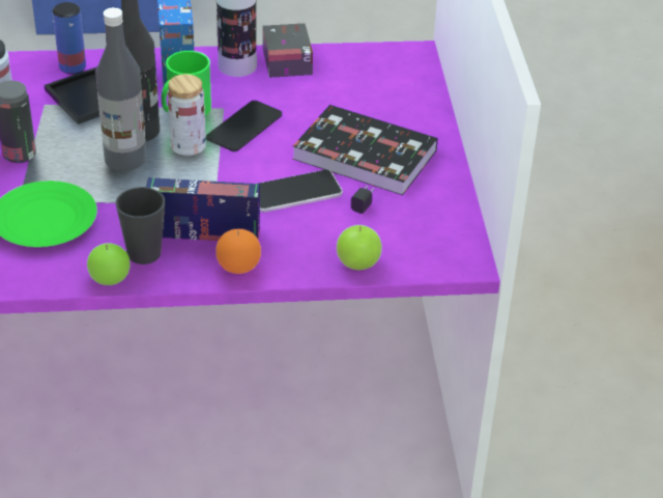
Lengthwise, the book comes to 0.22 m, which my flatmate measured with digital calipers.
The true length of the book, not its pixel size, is 0.22 m.
